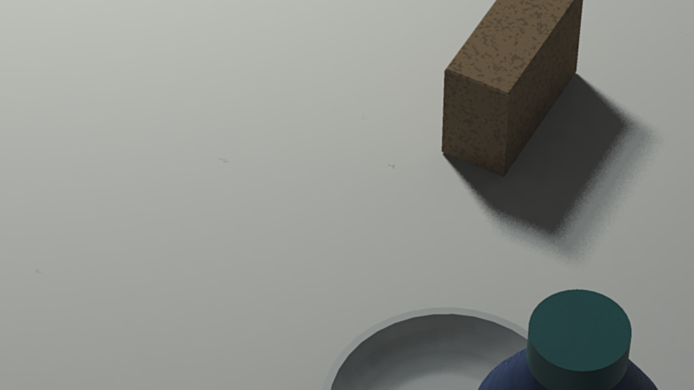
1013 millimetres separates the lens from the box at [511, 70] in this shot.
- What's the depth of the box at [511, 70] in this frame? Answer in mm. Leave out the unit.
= 1013
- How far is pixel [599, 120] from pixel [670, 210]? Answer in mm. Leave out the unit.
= 57
